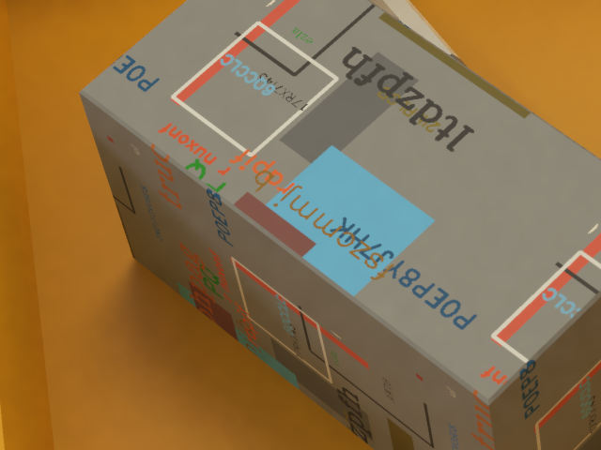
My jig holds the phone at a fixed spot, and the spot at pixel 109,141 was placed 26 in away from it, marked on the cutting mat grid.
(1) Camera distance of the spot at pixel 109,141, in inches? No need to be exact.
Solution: 26 in
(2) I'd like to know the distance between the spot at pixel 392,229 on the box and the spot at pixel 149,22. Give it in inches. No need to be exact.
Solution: about 7 in
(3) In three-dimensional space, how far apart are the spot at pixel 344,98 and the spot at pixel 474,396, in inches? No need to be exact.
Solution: about 4 in
